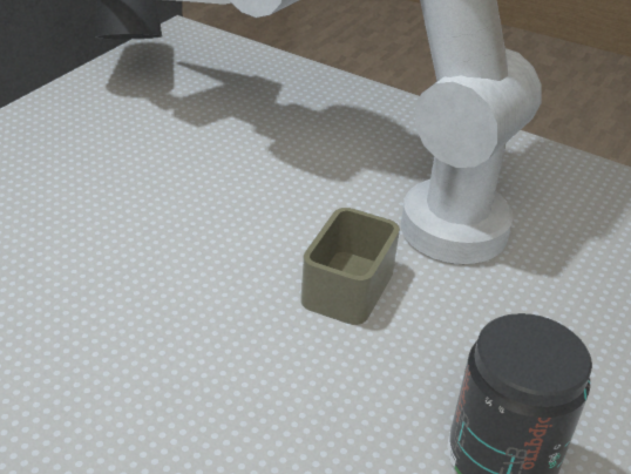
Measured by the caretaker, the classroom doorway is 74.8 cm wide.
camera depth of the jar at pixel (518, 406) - 58.8 cm
